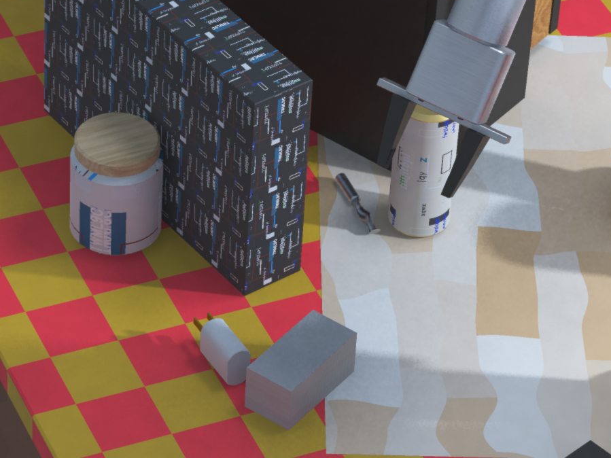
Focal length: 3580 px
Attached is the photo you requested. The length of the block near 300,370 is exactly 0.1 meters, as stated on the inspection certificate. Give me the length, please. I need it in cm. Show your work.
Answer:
Actual span = 10.0 cm (as stated)
So the length is 10.0 cm.
